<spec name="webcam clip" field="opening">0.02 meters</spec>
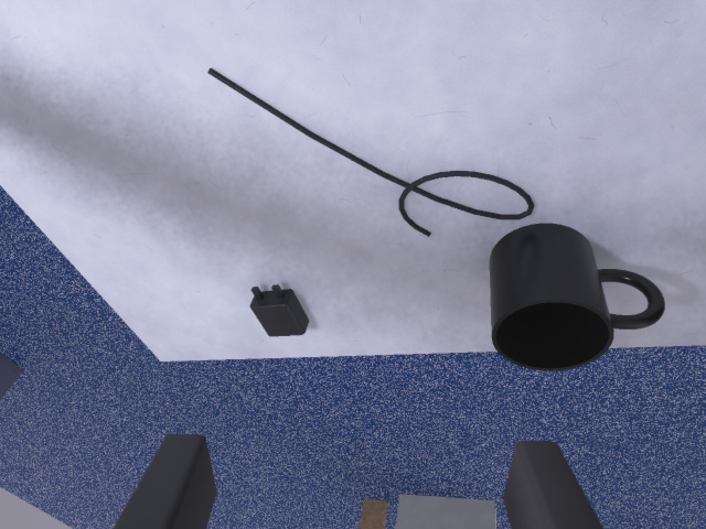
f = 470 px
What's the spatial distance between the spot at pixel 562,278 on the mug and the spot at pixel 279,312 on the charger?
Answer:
approximately 0.249 meters
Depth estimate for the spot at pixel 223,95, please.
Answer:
approximately 0.326 meters
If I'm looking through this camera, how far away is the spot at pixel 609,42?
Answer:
approximately 0.261 meters
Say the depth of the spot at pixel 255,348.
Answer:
approximately 0.535 meters
